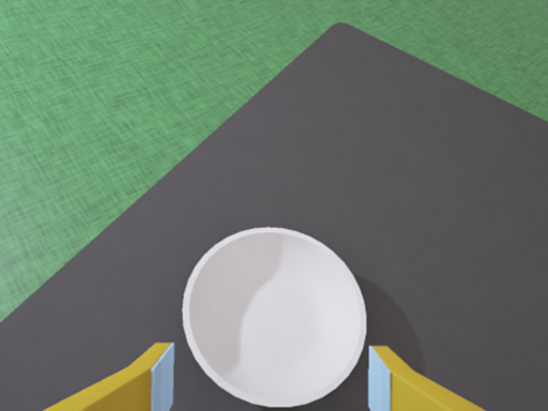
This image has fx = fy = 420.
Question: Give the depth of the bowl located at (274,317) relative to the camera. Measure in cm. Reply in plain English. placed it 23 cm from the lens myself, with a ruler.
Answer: The bowl located at (274,317) has a depth from the camera of 23 centimetres.

